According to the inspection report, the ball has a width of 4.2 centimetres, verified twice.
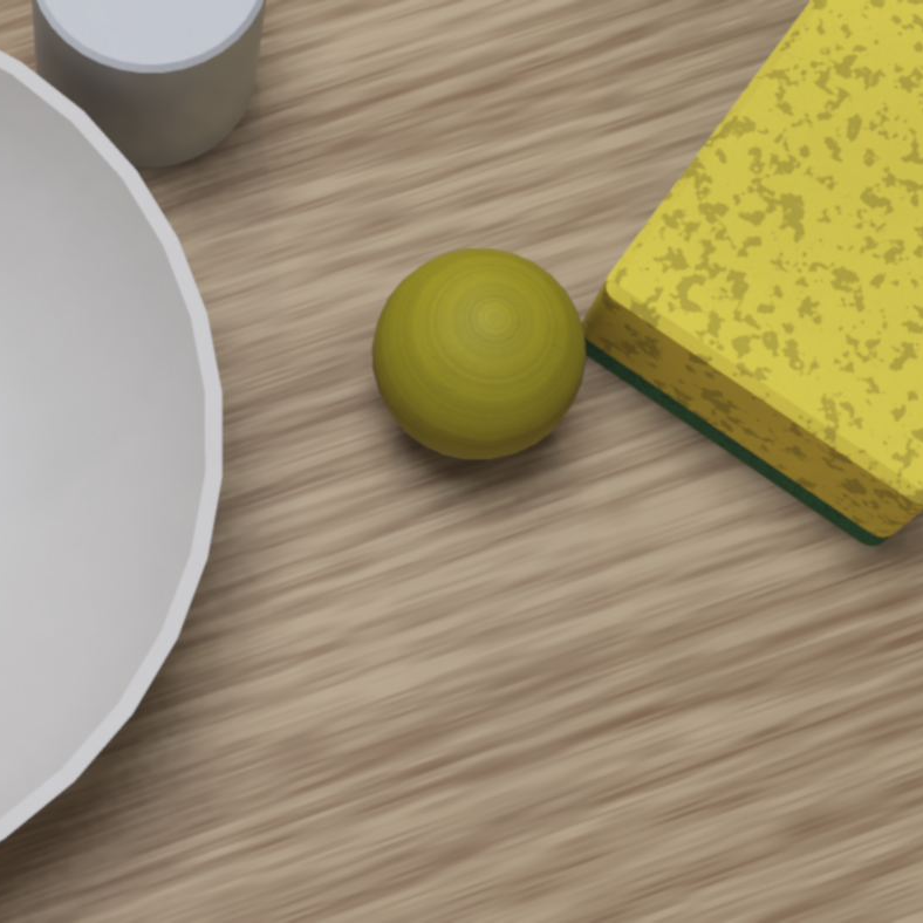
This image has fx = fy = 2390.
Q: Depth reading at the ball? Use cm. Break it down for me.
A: True size: about 4.2 cm (as stated)
Opposite edges: (373, 353), (585, 353)
Size in the image = 585 - 373 = 212 px
Depth = focal length * true size / size in the image = 2390 * 4.2 / 212 = 47.3 cm
